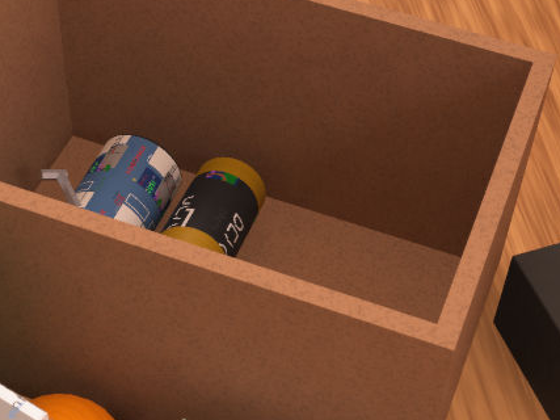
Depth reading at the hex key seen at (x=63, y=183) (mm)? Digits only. 734
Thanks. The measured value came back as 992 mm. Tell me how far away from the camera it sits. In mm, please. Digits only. 992
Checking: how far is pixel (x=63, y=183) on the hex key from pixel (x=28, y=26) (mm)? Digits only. 124
